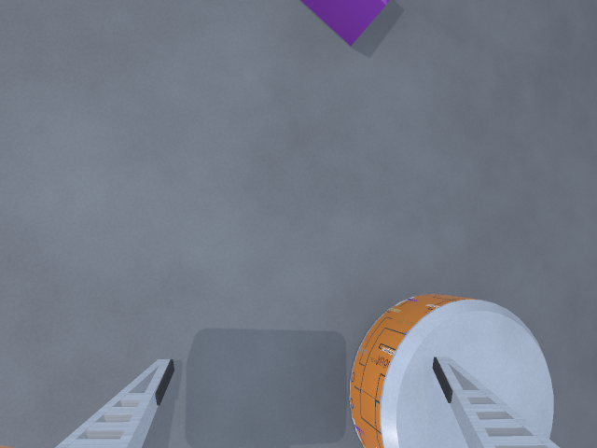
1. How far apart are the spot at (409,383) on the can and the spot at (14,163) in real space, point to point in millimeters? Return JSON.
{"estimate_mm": 166}
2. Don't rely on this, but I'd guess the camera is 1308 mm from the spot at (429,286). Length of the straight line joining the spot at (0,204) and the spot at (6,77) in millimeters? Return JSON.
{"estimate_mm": 47}
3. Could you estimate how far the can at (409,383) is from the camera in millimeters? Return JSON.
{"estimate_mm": 147}
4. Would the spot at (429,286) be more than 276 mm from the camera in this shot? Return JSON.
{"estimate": false}
